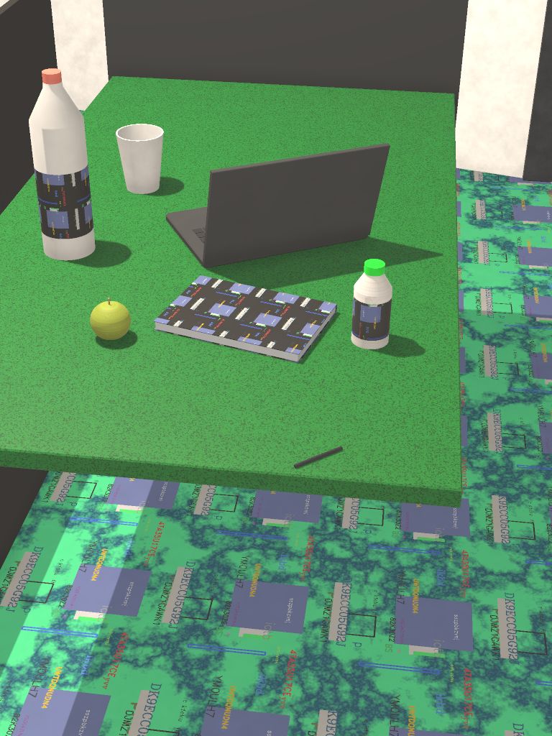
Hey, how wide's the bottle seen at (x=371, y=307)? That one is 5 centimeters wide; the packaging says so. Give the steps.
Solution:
Real size ~ 5.0 cm (from the question)
No estimate is needed, so the answer is 5.0 cm.
